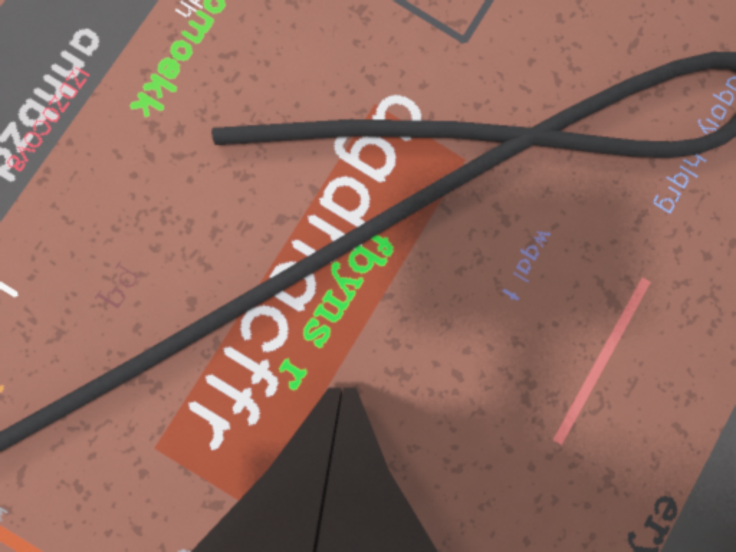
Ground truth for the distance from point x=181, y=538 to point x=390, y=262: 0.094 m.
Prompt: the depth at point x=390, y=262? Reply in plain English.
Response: Point x=390, y=262 sits 0.118 m from the camera.

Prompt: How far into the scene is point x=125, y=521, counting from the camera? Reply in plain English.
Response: Along the camera's viewing axis, point x=125, y=521 is 0.11 m out.

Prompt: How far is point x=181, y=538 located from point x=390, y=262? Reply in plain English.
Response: Straight-line distance, point x=181, y=538 to point x=390, y=262: 0.094 m.

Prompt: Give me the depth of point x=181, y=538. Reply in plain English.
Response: The distance between the lens and point x=181, y=538 is 0.11 m.

